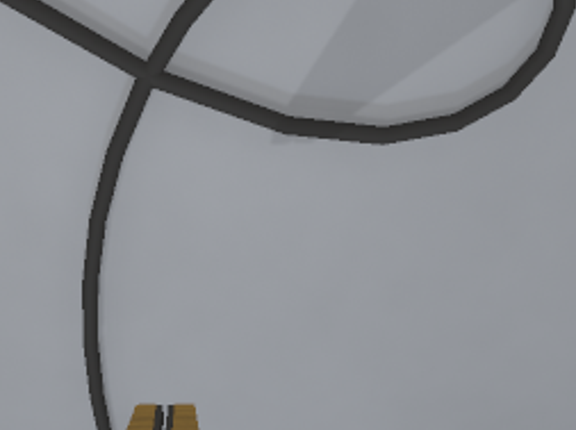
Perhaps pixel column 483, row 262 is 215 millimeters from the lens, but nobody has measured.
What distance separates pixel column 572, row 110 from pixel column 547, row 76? 14 millimeters
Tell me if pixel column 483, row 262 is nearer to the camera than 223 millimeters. yes
